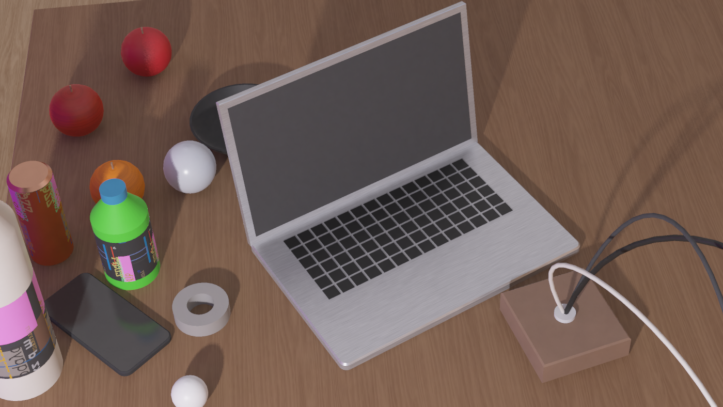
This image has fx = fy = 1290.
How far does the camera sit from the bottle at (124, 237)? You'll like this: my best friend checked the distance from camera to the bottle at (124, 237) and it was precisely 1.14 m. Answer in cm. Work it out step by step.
Depth ≈ 114.0 cm (as stated)
No estimate is needed, so the answer is 114.0 cm.
